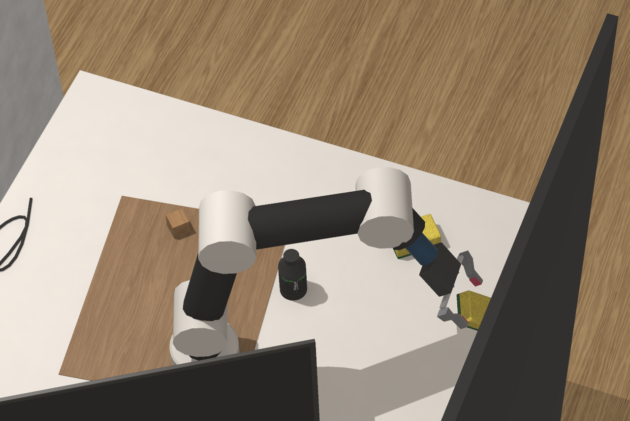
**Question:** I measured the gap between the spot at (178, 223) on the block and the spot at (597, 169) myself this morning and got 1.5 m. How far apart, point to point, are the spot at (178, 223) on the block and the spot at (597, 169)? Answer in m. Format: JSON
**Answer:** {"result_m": 1.5}

